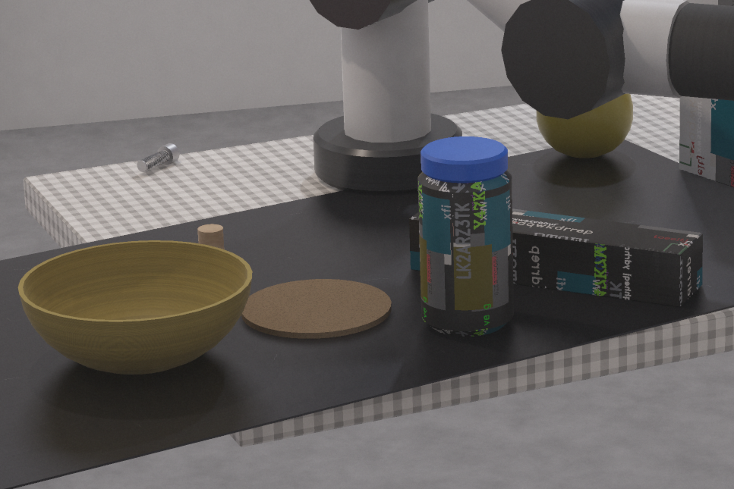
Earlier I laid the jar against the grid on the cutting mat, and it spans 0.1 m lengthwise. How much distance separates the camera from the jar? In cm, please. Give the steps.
Real span ≈ 10.0 cm (from the question)
Edges: (464, 136), (467, 336)
Apparent span = √((467 - 464)² + (336 - 136)²) = 200 px
Focal length ≈ 2510 px
Distance from the camera = focal length · real span / apparent span = 2510 · 10.0 / 200 = 125.5 cm
